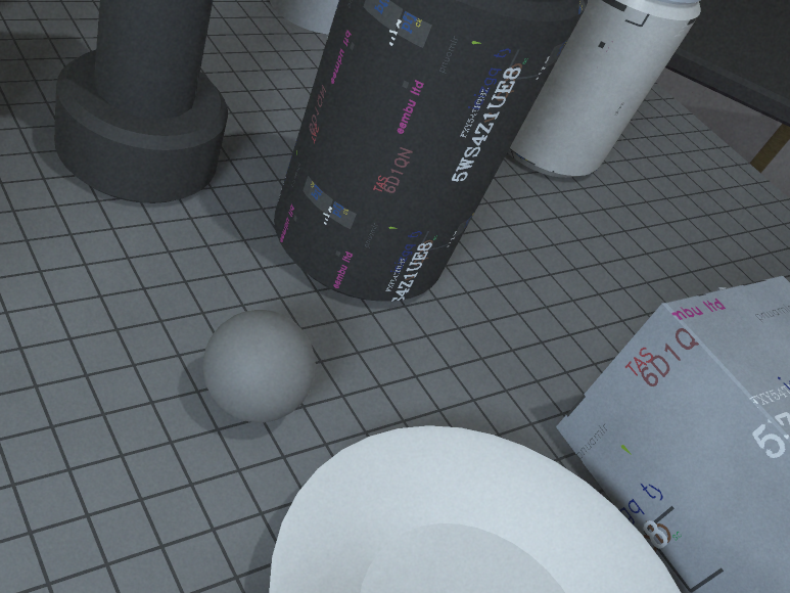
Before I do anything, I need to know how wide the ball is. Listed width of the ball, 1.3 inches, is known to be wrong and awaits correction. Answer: 1.5 inches
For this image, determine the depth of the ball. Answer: 10.5 inches
